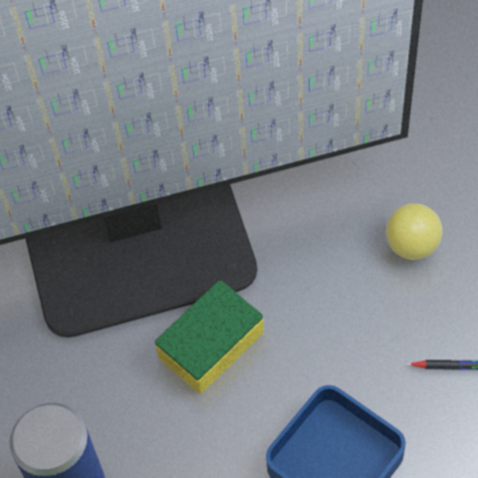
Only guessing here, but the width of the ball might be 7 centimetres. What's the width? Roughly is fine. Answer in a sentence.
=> Edge to edge, the ball spans 5 centimetres.
